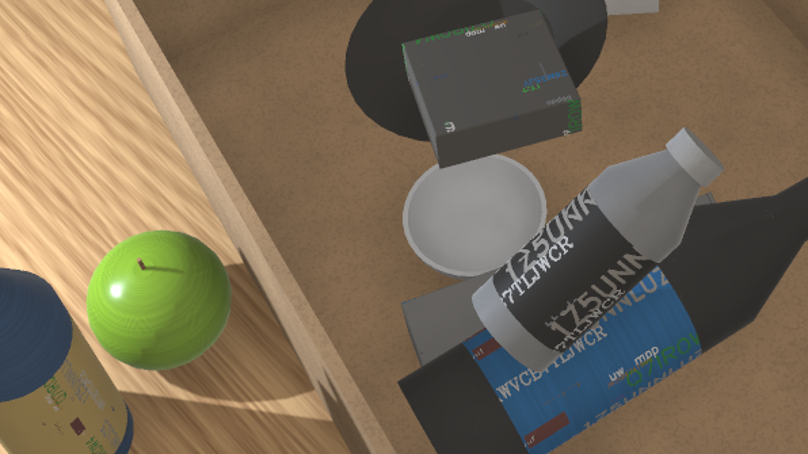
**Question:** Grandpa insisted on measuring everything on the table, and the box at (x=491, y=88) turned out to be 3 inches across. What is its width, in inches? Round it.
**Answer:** 3

